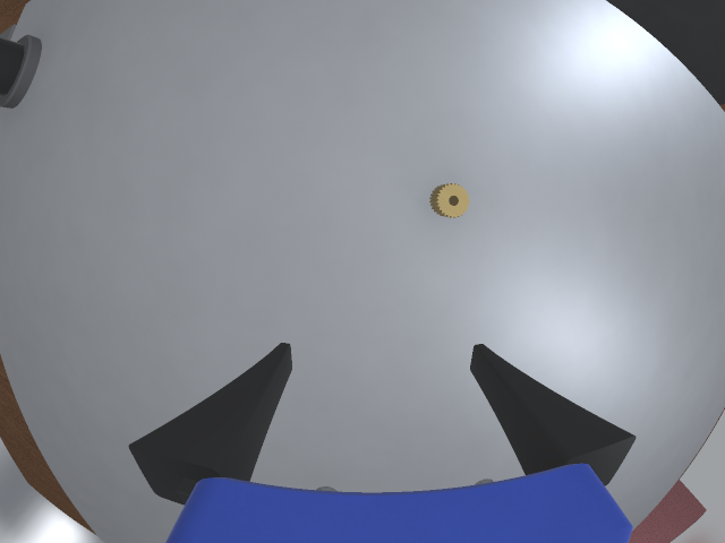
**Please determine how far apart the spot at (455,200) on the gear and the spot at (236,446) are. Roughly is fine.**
16 cm

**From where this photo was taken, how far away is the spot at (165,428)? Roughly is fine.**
7 cm

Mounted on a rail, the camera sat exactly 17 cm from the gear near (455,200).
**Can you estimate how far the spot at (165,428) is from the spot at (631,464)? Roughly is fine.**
56 cm

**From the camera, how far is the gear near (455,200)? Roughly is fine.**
17 cm

